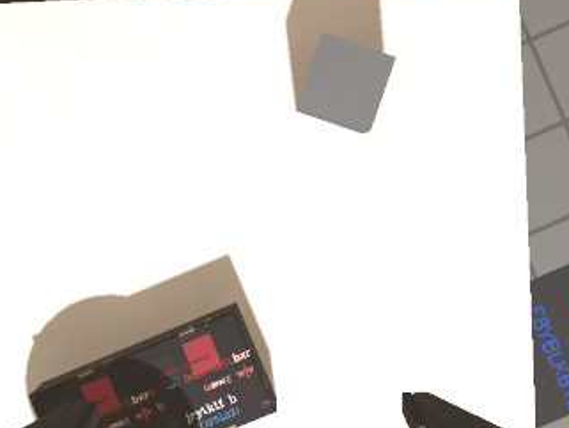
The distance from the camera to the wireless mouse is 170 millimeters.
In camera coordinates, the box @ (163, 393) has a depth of 331 millimeters.
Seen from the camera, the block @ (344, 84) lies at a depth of 306 millimeters.
